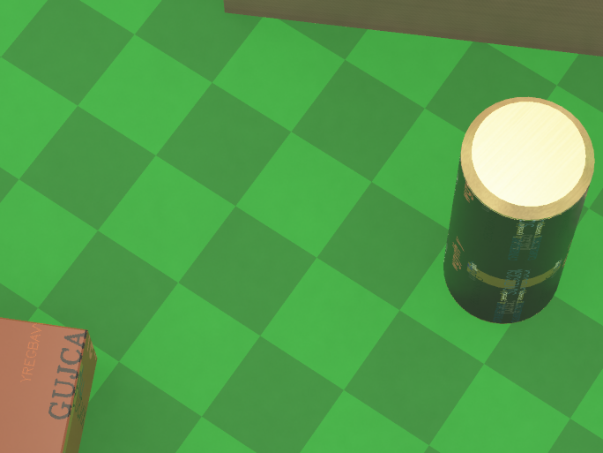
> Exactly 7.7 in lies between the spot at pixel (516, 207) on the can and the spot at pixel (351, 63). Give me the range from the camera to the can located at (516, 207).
31.1 in
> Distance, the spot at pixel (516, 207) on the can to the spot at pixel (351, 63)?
7.7 in
